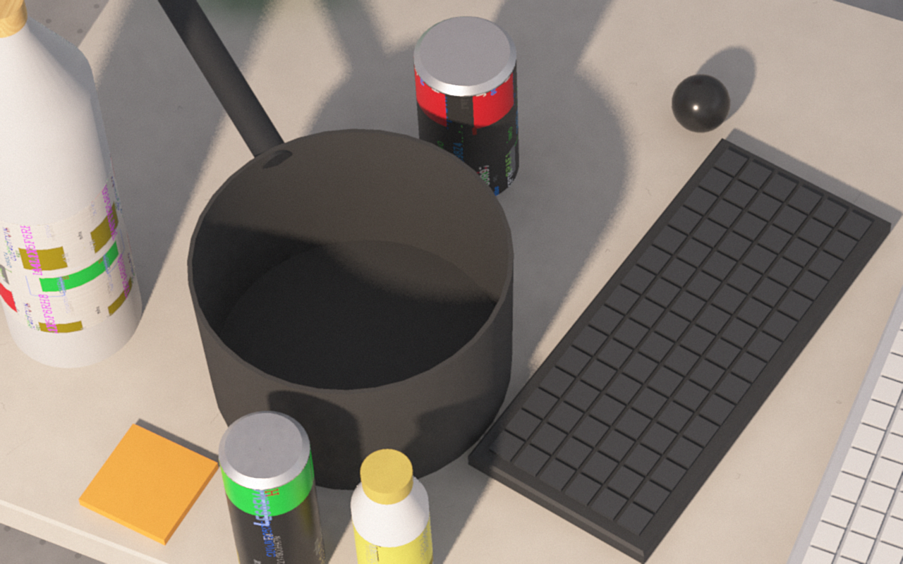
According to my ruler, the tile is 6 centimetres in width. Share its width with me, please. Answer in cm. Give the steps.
Actual size = 6.0 cm (given)
Answer: 6.0 cm
